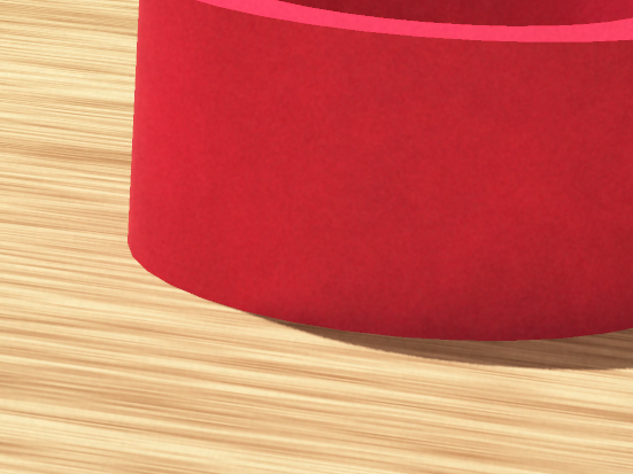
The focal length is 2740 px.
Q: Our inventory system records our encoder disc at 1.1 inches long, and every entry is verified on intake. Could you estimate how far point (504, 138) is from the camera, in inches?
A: Approximately 16.7 inches.
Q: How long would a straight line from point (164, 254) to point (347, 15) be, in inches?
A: Approximately 2.1 inches.
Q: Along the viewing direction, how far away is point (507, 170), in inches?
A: Approximately 16.7 inches.
